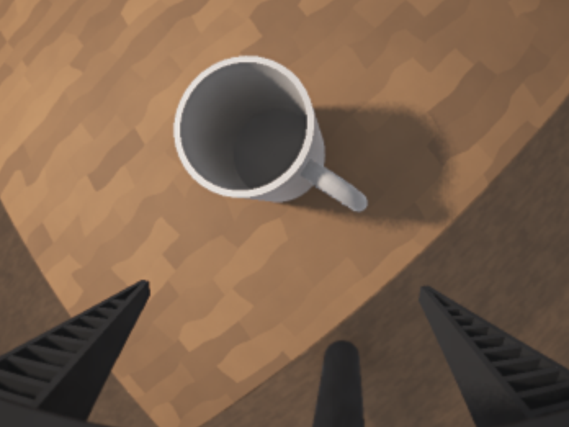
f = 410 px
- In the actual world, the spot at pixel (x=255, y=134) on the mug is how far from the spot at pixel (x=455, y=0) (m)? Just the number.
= 0.188
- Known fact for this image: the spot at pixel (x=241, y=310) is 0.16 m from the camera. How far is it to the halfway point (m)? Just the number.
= 0.08
